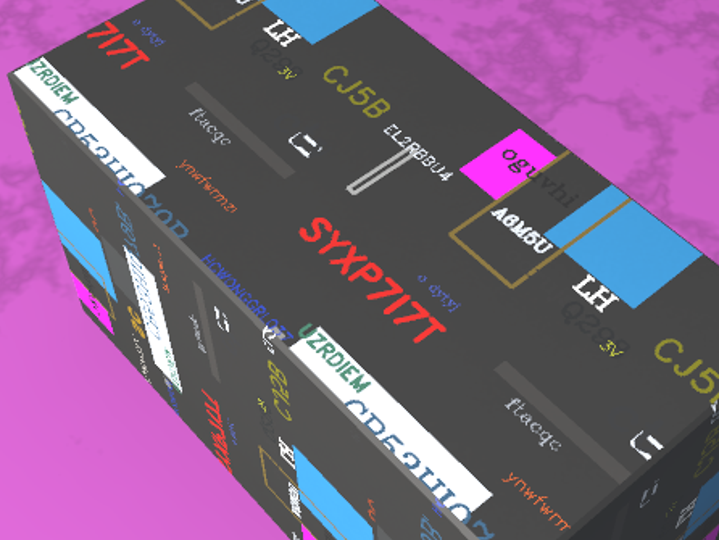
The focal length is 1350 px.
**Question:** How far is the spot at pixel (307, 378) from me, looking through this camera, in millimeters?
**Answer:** approx. 195mm

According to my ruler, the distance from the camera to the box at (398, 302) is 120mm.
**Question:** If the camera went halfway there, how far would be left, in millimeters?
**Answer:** 60mm

